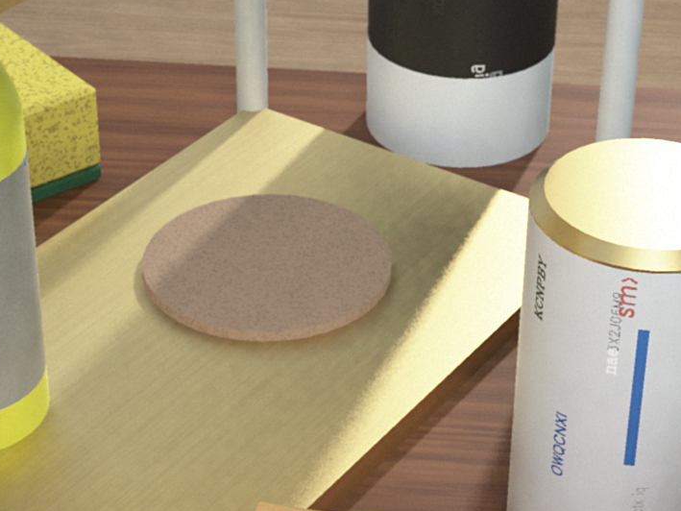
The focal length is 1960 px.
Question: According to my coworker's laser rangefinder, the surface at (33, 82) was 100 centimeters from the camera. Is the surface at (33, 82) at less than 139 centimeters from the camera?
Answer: yes

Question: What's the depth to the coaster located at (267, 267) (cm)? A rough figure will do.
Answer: 92

